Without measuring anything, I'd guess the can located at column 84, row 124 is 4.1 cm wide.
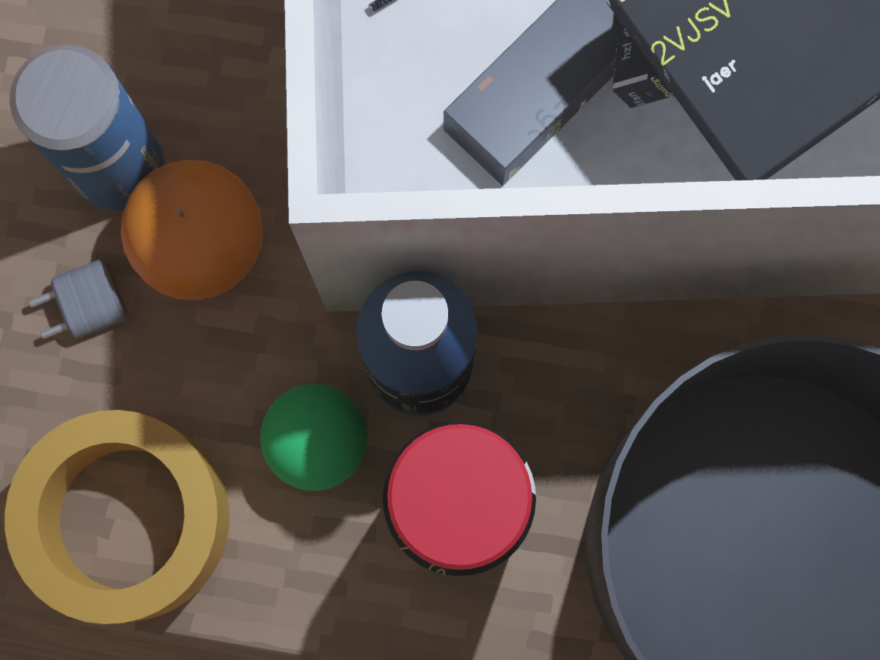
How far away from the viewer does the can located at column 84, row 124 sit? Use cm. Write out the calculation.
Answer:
Physical span: about 5.3 cm
Edge pixels: (48, 160), (124, 89)
Span in pixels = sqrt((124 - 48)^2 + (160 - 89)^2) = 104 px
Focal length: about 1570 px
Depth = focal length * physical span / span in pixels = 1570 * 5.3 / 104 = 80.0 cm
